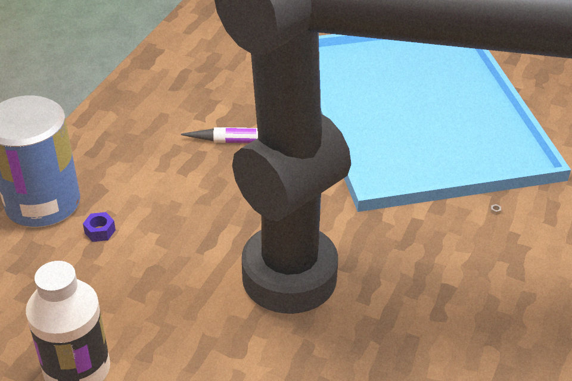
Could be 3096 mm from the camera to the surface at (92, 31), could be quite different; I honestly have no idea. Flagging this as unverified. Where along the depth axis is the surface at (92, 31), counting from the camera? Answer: The surface at (92, 31) sits 2291 mm from the camera.
